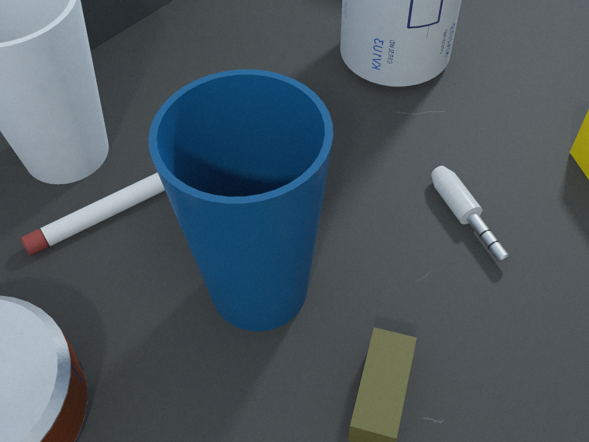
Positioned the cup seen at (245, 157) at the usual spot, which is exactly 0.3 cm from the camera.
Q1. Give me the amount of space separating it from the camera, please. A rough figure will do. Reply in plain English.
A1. I think there's been a mix-up: it looks like 0.3 m, not 0.3 cm.

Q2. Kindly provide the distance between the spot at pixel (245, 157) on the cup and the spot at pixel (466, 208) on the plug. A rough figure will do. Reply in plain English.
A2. Looks like 0.12 m.

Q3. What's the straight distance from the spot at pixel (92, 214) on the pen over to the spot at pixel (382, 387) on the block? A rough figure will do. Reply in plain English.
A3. Somewhere around 0.17 m.

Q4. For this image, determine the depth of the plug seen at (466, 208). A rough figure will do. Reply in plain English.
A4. Roughly 0.35 m from the viewpoint.

